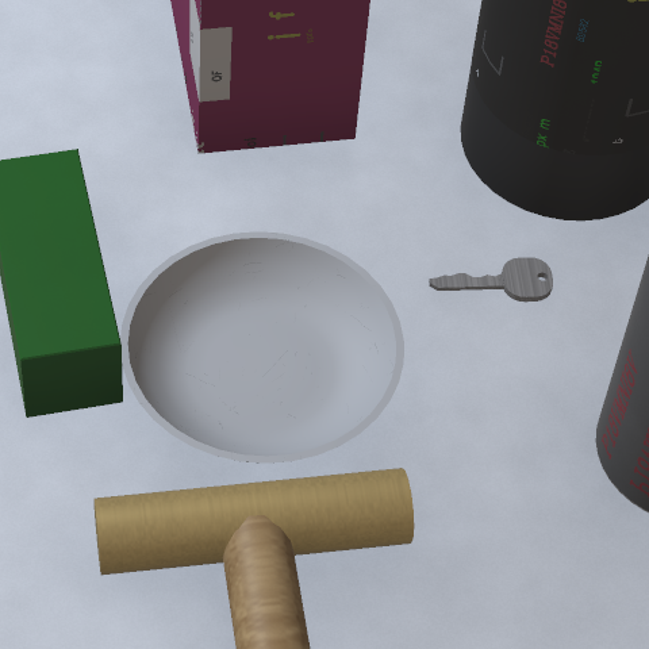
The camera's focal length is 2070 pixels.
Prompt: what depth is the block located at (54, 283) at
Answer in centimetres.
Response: 76 cm

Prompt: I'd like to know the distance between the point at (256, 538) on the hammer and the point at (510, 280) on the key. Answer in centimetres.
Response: 16.7 cm

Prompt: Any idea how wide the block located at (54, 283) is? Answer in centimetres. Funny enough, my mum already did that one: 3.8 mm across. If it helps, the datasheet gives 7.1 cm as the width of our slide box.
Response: Roughly 3.8 cm. The 3.8 mm figure must have the wrong number or unit.

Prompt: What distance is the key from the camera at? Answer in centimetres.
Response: 80.9 cm

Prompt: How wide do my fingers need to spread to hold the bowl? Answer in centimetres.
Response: 10.4 cm

